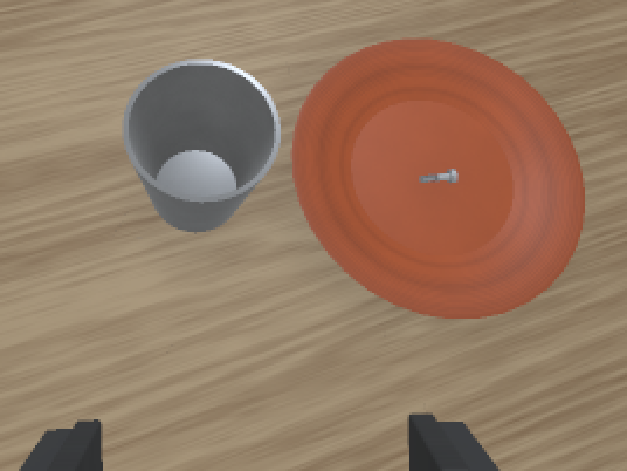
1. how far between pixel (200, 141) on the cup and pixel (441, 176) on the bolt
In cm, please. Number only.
16.4
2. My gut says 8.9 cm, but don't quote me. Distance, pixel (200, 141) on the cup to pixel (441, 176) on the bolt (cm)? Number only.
16.4
